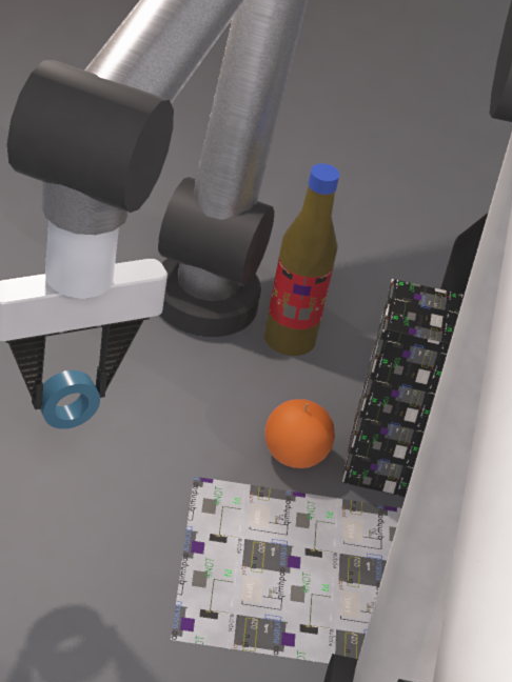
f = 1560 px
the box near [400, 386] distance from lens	150.9 centimetres
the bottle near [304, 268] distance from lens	166.1 centimetres
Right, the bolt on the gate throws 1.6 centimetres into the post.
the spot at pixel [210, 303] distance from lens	173.6 centimetres
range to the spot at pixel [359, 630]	146.8 centimetres
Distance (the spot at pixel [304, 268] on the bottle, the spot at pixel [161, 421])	22.3 centimetres
